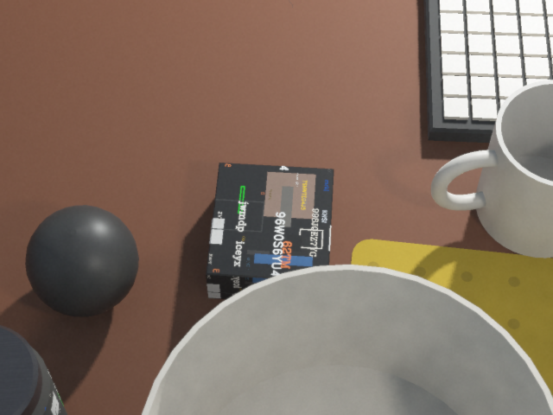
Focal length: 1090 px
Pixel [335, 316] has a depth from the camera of 59.2 cm.
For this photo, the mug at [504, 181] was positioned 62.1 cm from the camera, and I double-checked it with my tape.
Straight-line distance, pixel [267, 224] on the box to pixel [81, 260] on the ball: 11.3 cm.
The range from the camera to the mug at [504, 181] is 62.1 cm.
